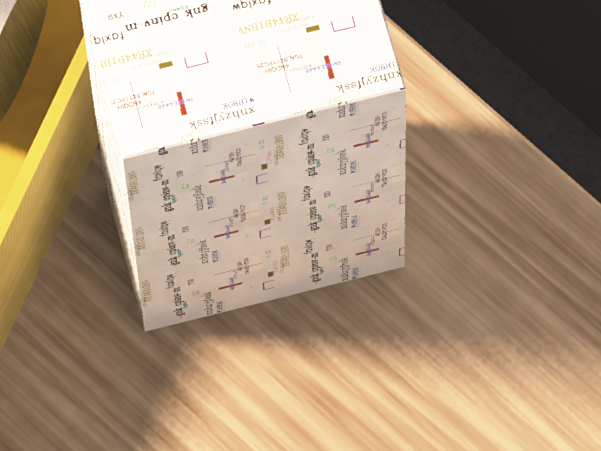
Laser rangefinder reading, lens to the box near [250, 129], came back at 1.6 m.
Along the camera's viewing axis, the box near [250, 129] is 1.6 m out.
